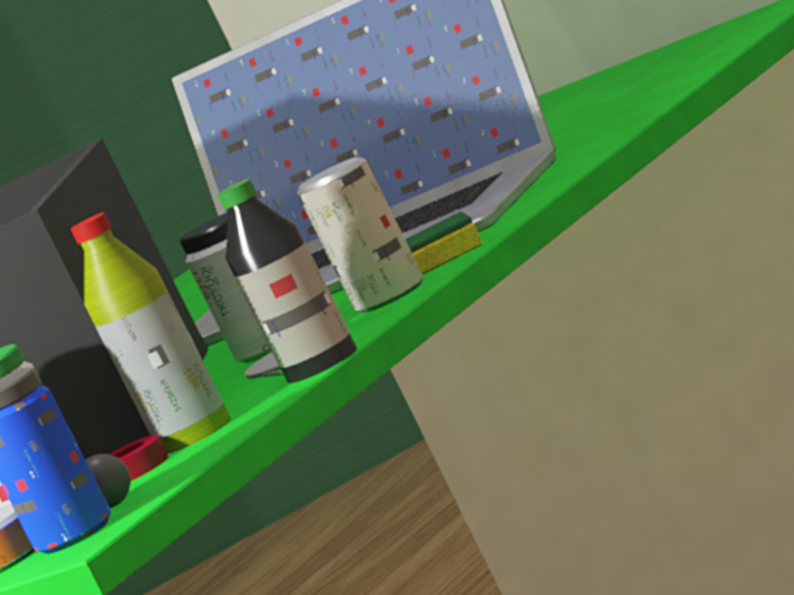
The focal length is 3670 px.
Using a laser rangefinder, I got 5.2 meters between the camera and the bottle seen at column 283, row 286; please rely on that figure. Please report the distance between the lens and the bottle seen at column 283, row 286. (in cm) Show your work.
Distance ~ 520.0 cm (from the question)
No estimate is needed, so the answer is 520.0 cm.
